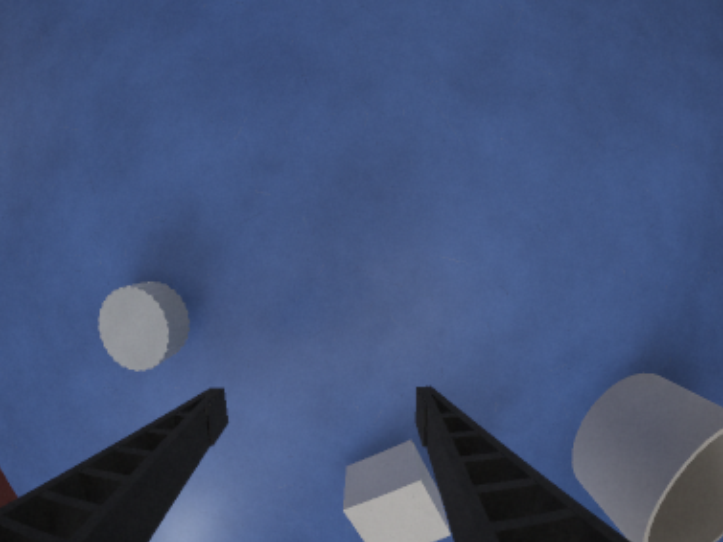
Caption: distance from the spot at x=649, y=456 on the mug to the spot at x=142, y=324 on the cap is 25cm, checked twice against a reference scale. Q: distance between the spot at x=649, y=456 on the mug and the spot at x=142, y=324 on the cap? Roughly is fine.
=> According to the information above, 25cm.
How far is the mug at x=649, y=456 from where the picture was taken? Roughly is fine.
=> The depth is 15cm.
